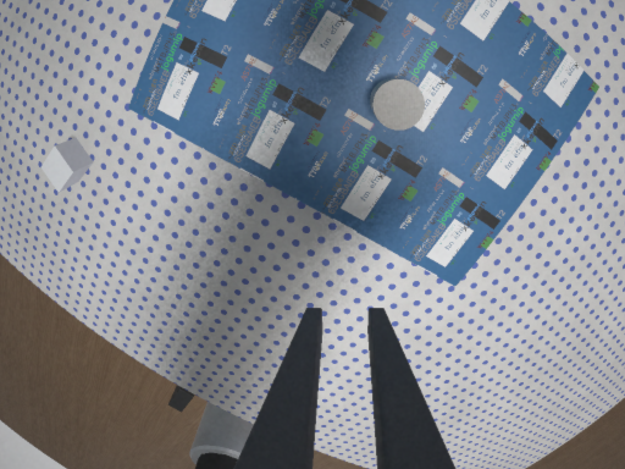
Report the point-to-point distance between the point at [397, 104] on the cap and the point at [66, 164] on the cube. 8.4 inches
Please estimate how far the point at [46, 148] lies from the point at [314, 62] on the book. 8.5 inches
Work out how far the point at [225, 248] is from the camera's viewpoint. 9.7 inches
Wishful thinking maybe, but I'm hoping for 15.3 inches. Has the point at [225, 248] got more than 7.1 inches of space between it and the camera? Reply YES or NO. YES
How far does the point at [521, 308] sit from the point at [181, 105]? 11.1 inches
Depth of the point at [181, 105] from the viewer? 7.5 inches
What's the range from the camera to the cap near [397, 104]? 6.2 inches
